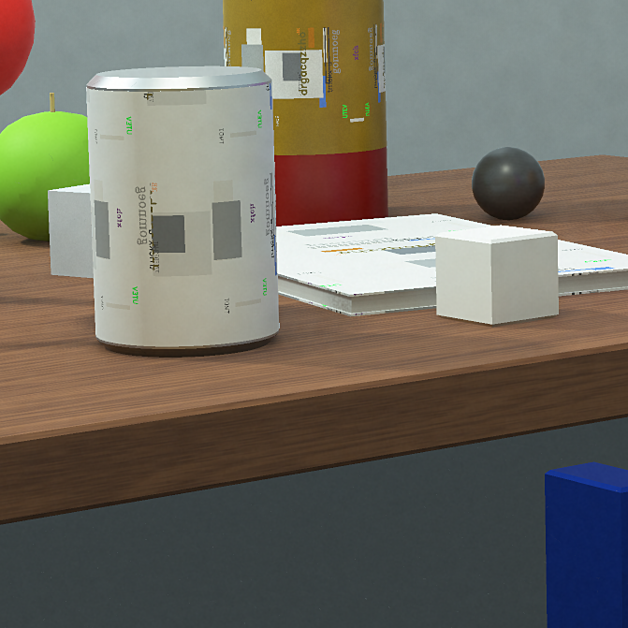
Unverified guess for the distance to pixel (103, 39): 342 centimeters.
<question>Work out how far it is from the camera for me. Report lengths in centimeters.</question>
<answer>roughly 465.5 cm</answer>
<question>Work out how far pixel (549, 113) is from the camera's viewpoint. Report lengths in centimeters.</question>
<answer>roughly 460.5 cm</answer>
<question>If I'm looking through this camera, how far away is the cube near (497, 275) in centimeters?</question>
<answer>roughly 112.6 cm</answer>
